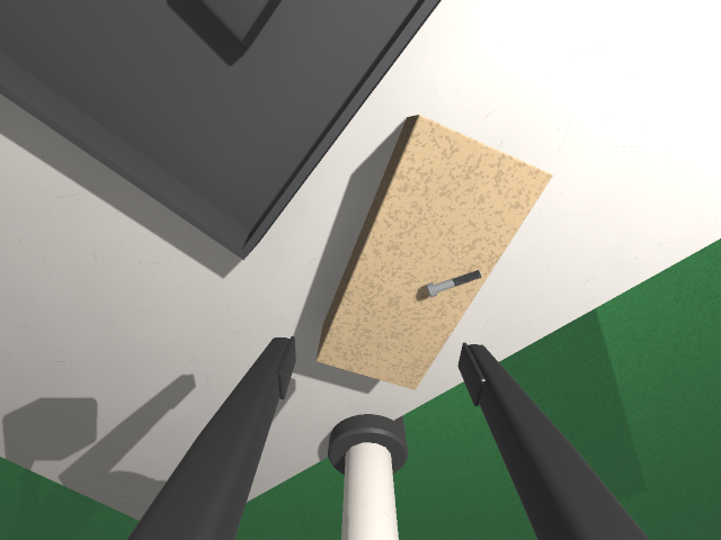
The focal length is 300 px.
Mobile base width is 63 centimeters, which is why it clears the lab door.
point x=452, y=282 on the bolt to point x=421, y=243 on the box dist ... 3.3 centimeters.
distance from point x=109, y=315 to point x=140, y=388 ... 9.2 centimeters.
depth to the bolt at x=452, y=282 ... 19.5 centimeters.
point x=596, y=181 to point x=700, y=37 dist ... 9.3 centimeters.
